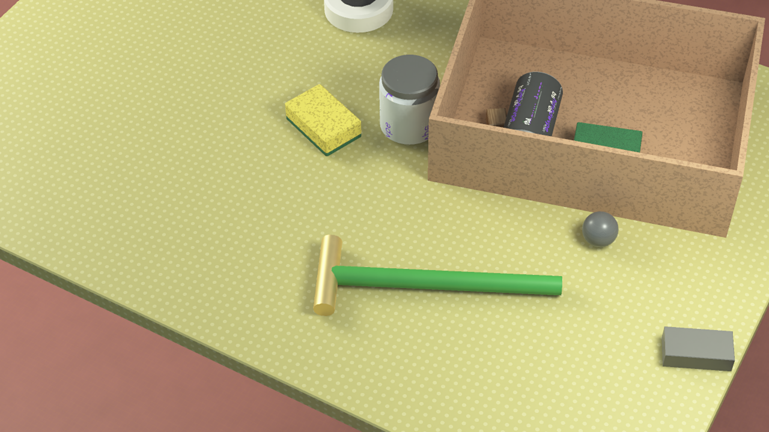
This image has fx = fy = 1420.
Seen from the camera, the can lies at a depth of 1.9 m.
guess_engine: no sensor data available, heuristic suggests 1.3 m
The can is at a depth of 1.9 m.
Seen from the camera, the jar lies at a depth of 1.9 m.
